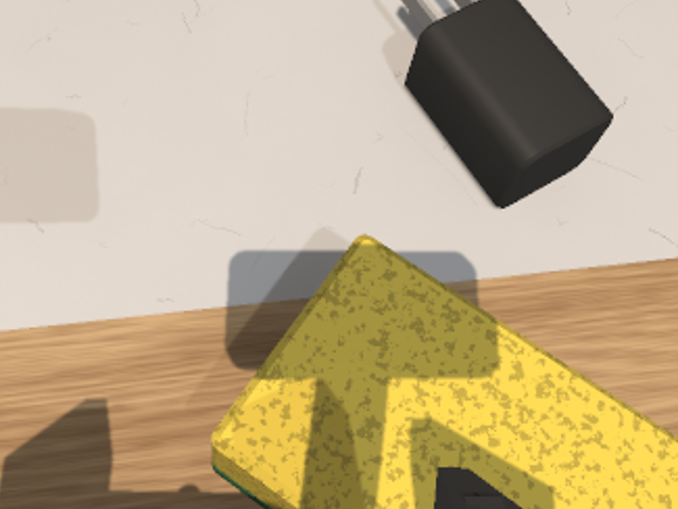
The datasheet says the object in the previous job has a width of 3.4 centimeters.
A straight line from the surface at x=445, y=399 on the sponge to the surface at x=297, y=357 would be 3.2 centimeters long.
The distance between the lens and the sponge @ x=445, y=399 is 21 centimeters.
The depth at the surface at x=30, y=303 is 23.8 centimeters.
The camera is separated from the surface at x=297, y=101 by 26.9 centimeters.
